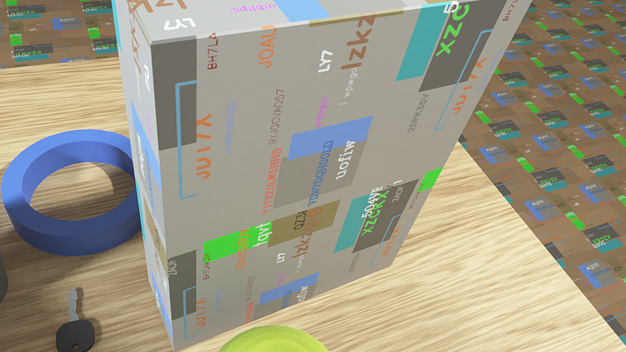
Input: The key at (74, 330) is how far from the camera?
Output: 31.4 cm
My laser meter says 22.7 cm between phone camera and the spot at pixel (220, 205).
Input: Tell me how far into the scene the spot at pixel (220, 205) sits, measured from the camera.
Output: 22.7 cm
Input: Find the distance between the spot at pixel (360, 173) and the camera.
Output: 26.5 cm
